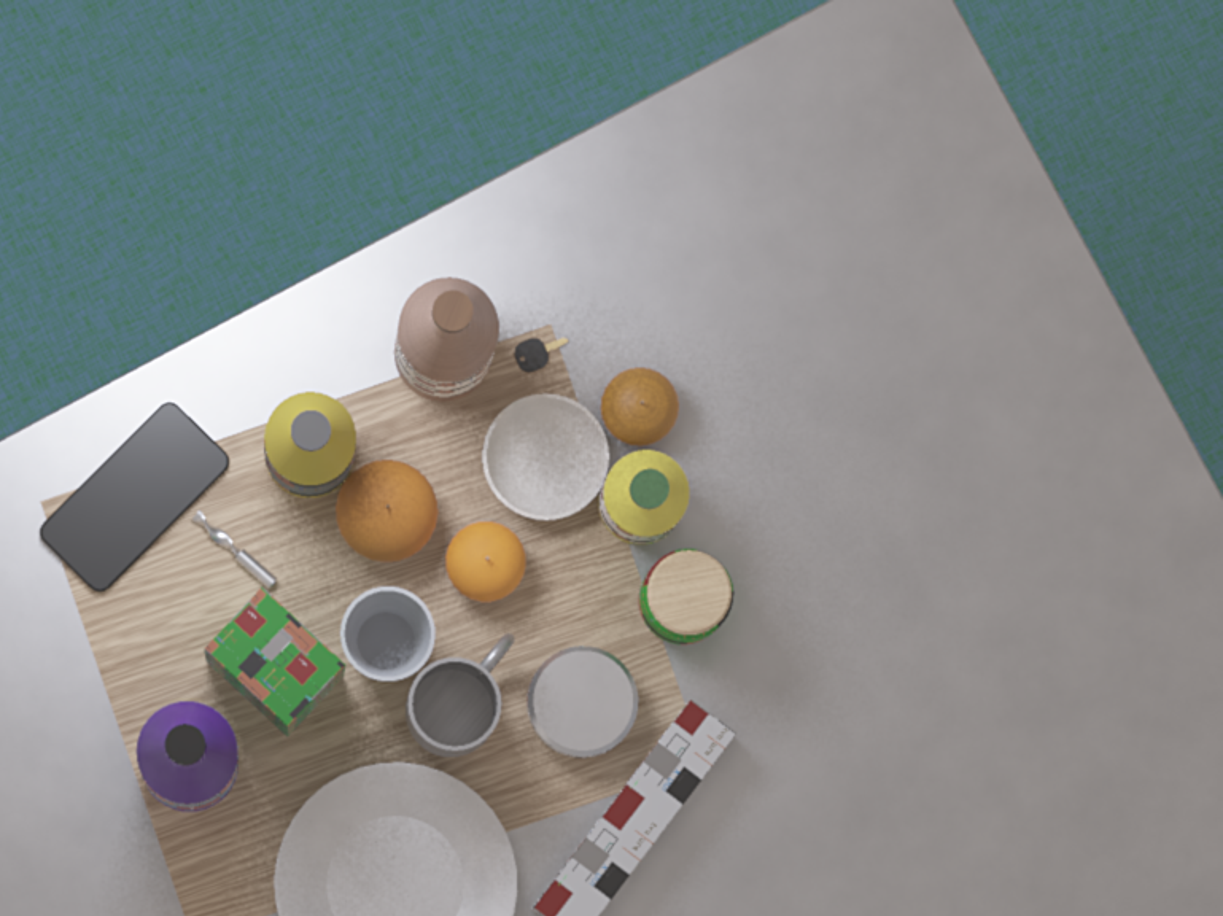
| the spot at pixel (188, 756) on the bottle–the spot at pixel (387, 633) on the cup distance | 0.35 metres |
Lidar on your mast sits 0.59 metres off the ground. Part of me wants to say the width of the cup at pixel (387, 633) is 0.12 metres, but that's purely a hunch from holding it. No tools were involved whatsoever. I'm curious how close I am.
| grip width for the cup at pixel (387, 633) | 0.07 metres |
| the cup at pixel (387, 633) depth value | 5.48 metres |
